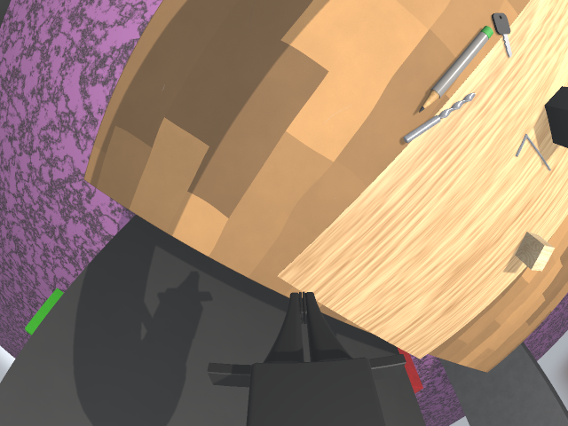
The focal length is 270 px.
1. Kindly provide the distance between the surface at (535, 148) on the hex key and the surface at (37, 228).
193.8 centimetres.
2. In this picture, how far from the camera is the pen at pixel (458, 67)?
16.5 centimetres.
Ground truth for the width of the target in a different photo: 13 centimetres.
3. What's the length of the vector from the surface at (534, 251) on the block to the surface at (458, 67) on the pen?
25.4 centimetres.
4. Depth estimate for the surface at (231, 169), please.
21.2 centimetres.
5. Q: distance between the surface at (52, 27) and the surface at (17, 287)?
192.2 centimetres.
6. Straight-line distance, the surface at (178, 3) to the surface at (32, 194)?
154.2 centimetres.
